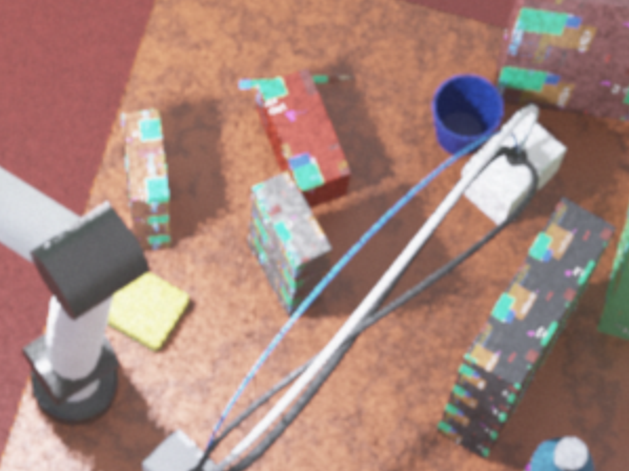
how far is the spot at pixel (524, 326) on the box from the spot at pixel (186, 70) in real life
0.56 meters.

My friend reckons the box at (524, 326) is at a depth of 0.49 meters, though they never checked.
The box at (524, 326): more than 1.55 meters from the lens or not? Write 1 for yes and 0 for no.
1

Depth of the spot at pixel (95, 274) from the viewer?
2.02 meters.

